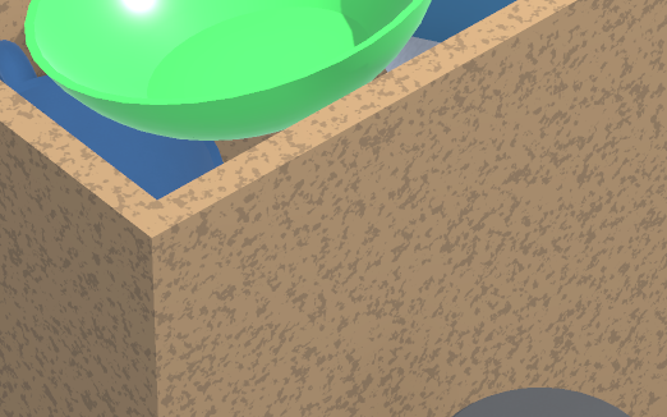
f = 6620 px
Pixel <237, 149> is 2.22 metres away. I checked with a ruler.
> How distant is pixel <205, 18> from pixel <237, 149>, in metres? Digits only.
0.18
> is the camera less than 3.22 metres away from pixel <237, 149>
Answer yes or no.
Yes
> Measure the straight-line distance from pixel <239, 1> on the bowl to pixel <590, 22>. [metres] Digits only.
0.15
